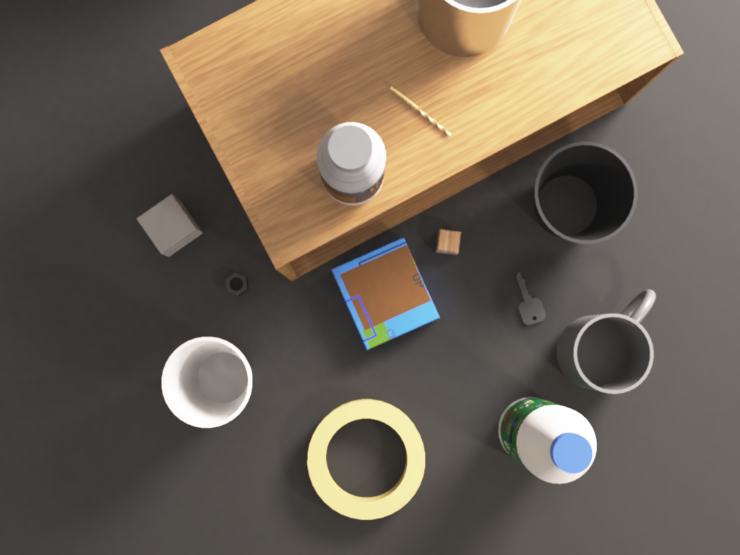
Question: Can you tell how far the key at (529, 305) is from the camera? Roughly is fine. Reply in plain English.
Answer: About 95cm.

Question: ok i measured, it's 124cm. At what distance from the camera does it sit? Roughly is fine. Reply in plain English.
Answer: The camera is 124cm from the key at (529, 305).

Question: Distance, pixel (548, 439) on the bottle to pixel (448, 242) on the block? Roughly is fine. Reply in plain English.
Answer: I get 30cm.

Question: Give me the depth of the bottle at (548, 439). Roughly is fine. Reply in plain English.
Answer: Depth: 102cm.

